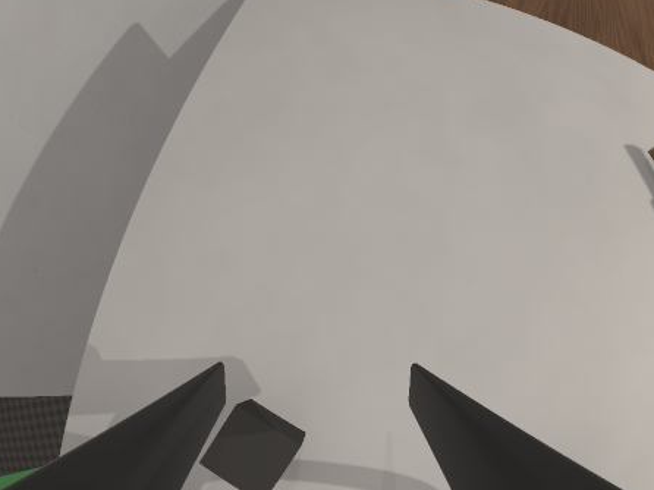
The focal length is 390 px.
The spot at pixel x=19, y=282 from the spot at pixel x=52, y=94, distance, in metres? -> About 0.242 m.
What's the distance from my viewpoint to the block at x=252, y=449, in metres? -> About 0.135 m.
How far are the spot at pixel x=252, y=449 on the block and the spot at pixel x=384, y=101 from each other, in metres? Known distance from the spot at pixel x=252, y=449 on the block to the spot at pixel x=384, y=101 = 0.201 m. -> 0.201 m.
